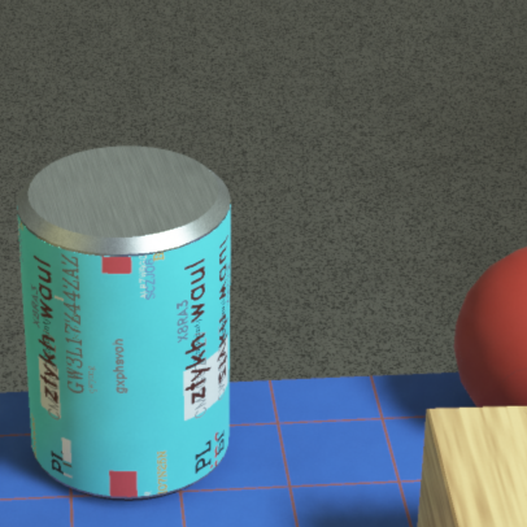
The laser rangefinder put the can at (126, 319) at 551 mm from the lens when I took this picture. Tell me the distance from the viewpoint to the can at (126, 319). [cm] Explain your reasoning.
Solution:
Distance ≈ 55.1 cm (given)
So the depth is 55.1 cm.
